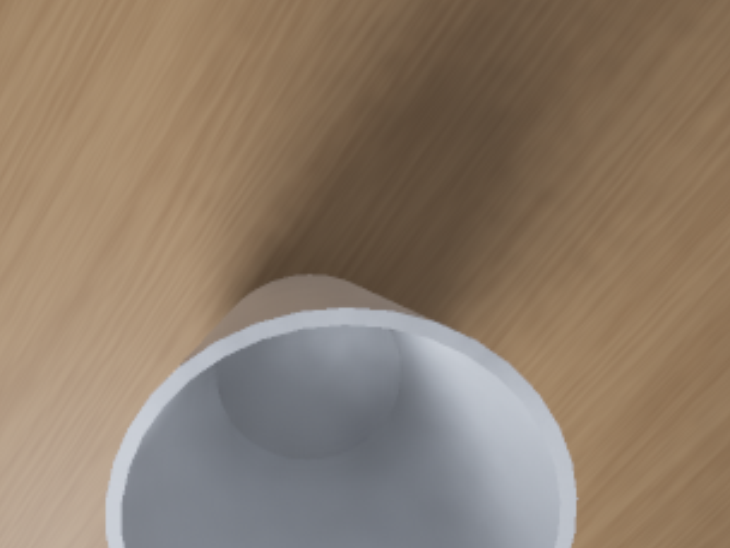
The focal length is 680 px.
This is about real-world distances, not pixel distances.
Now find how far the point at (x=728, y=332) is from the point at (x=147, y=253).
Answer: 175 mm.
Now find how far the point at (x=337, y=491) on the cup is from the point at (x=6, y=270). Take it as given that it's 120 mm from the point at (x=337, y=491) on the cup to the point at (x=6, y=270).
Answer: 120 mm.
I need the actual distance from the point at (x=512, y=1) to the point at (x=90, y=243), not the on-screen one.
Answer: 132 mm.
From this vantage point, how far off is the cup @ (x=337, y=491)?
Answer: 198 mm.
